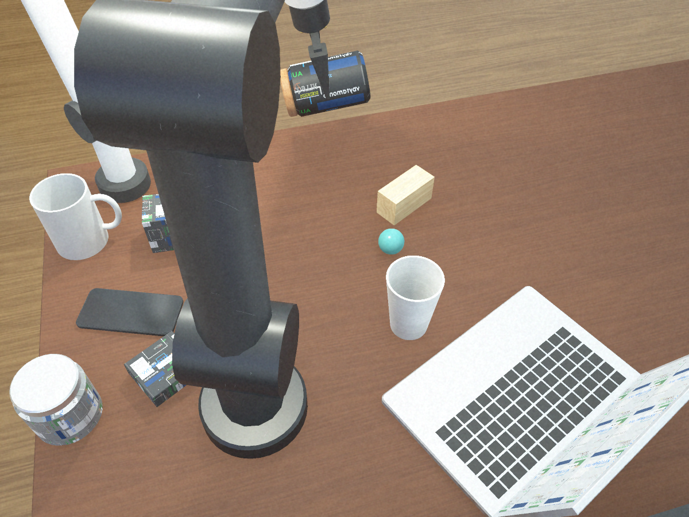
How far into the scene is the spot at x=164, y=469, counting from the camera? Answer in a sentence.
Its depth is about 795 millimeters.
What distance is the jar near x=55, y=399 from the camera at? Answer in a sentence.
The jar near x=55, y=399 sits about 753 millimeters away.
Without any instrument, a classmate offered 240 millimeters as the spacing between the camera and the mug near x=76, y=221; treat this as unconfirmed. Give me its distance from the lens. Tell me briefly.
Roughly 959 millimeters.
